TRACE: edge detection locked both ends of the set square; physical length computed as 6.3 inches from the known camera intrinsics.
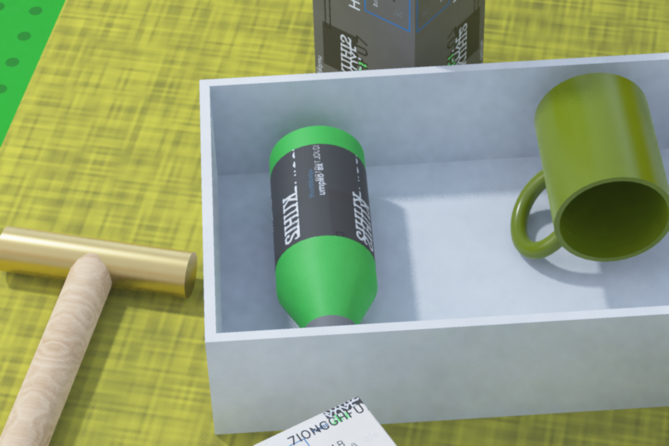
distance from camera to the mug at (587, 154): 43.8 inches
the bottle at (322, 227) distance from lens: 43.9 inches
